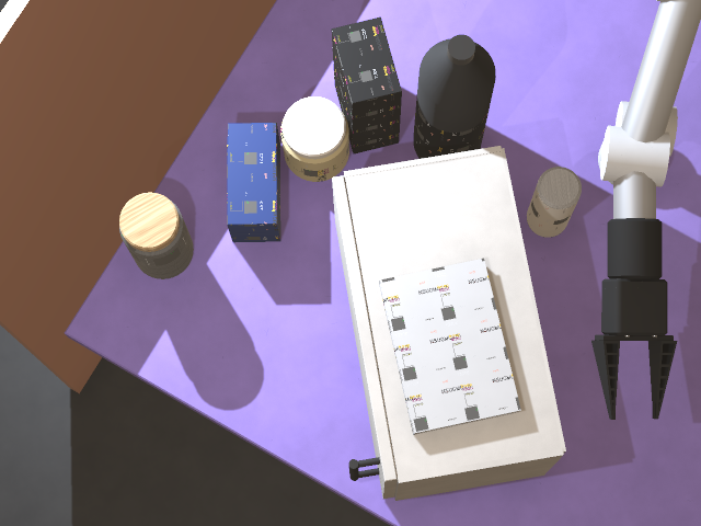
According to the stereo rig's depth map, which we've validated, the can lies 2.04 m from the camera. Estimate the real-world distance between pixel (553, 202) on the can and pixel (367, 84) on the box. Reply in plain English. A straight line from pixel (553, 202) on the can to pixel (367, 84) on the box would be 0.29 m long.
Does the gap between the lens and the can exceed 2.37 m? no
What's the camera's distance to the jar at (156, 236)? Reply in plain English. Seen from the camera, the jar at (156, 236) lies at a depth of 2.03 m.
